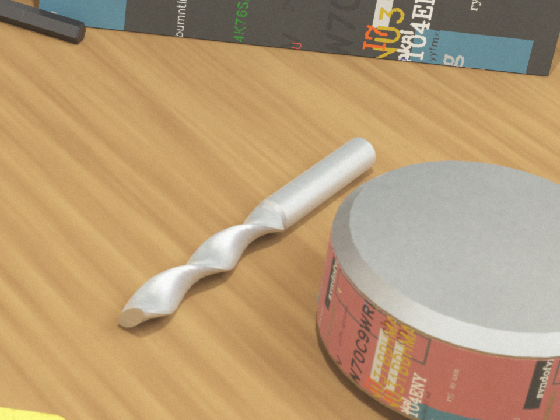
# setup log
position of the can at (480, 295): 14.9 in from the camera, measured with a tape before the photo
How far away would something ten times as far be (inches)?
149 in
